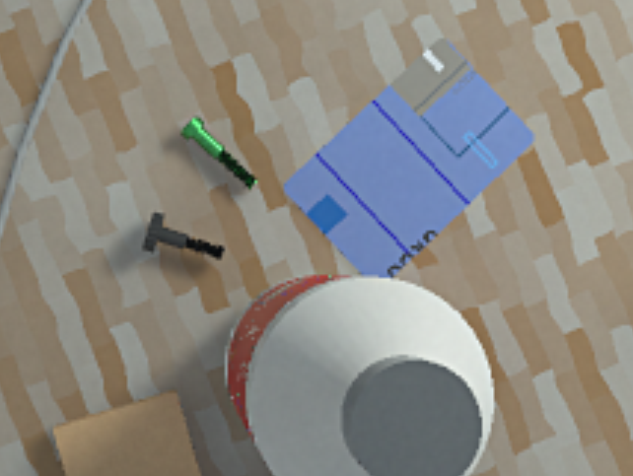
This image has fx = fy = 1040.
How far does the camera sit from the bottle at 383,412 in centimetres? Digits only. 23.4
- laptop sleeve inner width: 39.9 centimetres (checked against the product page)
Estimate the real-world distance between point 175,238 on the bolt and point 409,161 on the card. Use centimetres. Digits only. 9.4
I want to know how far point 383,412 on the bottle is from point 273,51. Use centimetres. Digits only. 19.5
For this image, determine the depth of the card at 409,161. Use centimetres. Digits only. 39.7
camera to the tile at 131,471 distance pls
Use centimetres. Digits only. 37
